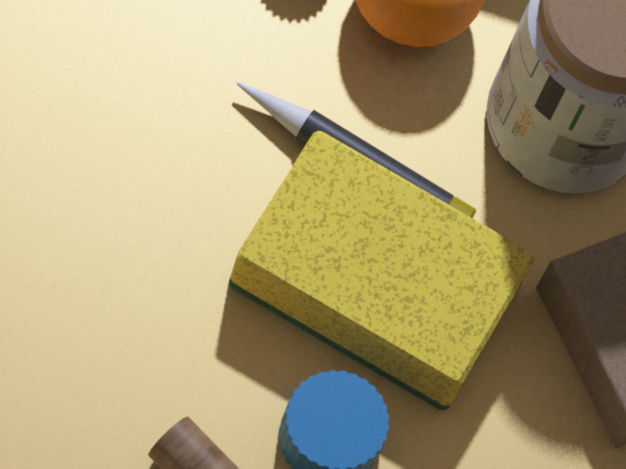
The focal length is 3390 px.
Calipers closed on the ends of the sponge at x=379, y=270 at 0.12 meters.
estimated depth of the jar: 1.53 meters
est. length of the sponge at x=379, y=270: 0.12 meters
